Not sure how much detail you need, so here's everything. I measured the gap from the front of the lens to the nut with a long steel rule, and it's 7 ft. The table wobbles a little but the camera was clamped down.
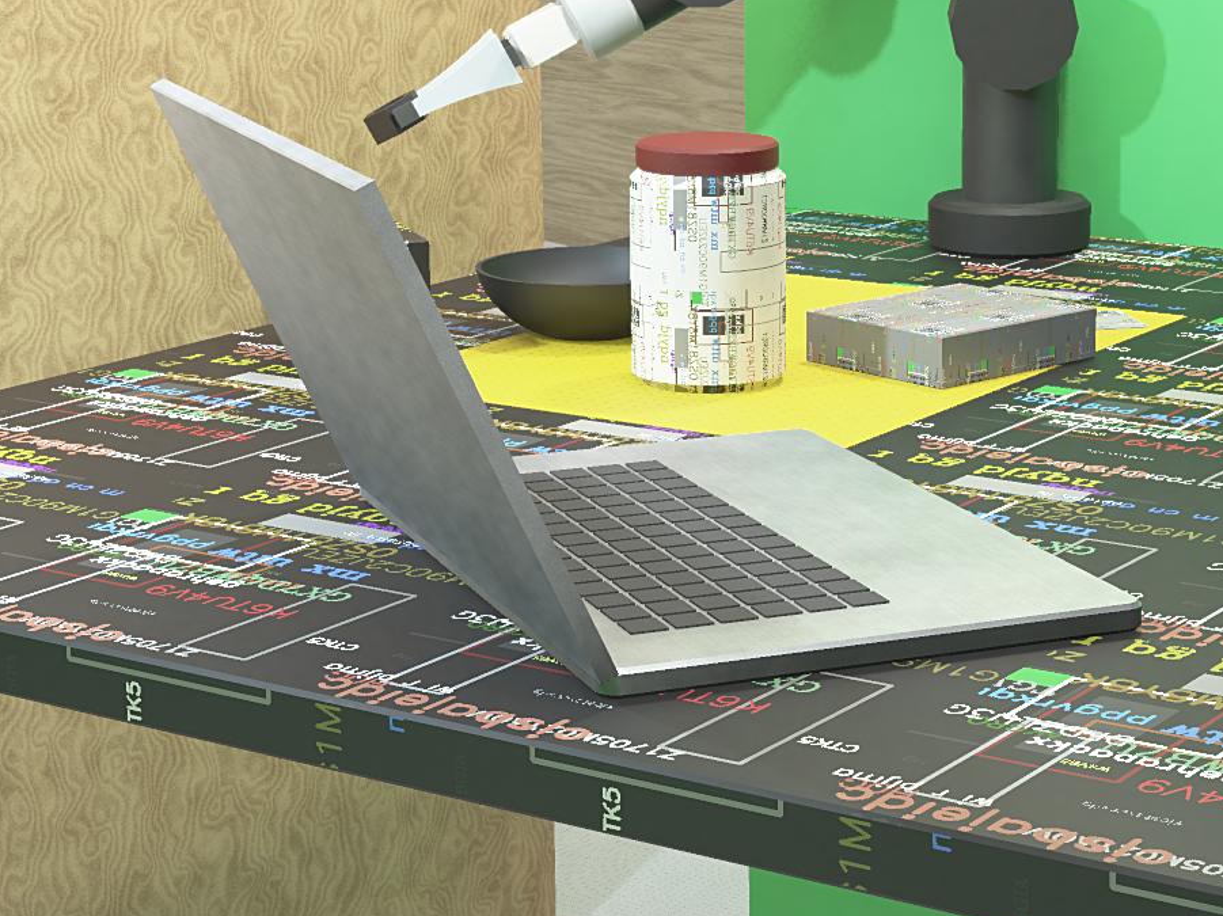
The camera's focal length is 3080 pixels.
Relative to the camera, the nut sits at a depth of 7 ft.
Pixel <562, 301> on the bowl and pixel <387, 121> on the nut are 1.3 ft apart.
